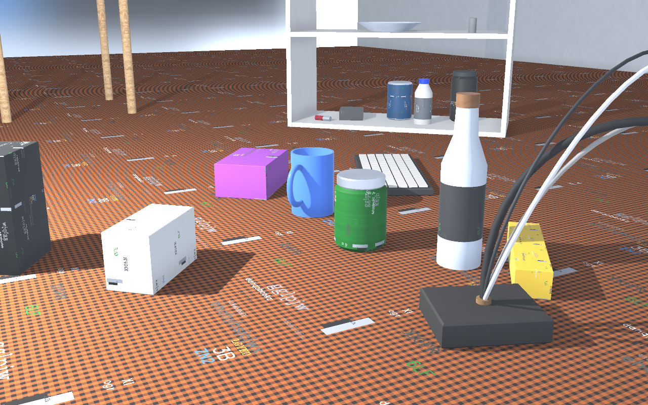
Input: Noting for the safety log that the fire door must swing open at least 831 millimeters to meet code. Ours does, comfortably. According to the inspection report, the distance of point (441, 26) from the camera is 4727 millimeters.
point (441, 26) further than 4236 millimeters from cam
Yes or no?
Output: Yes
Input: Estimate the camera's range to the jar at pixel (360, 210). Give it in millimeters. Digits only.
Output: 891
